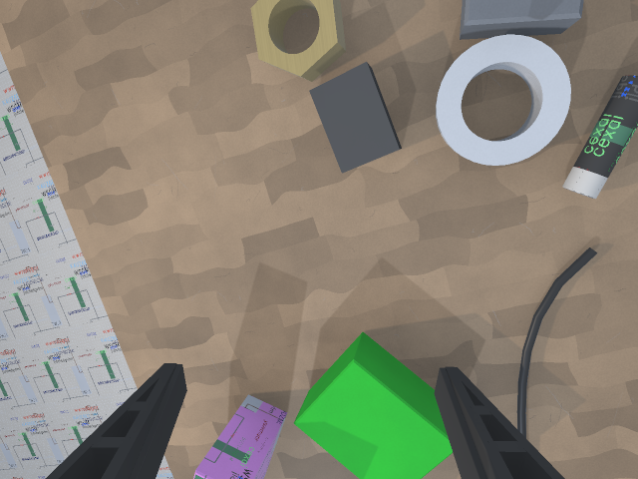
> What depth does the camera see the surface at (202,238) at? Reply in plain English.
Estimated at 9.7 inches.
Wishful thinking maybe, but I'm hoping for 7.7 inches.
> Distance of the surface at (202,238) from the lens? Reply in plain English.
Maybe 9.7 inches.
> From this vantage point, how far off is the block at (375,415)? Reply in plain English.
8.2 inches from the camera.
